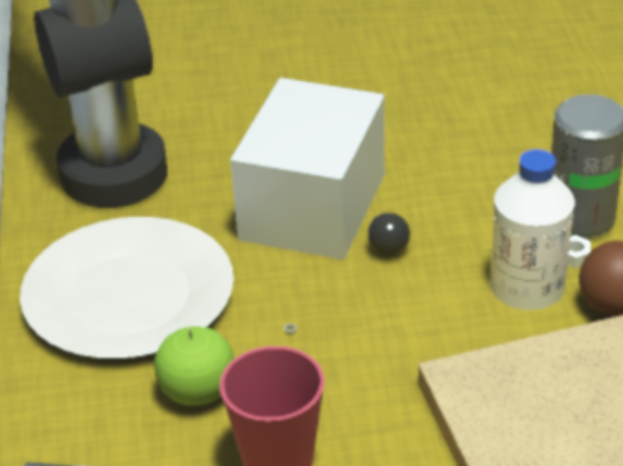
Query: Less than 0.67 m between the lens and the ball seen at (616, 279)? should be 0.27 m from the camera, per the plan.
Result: no
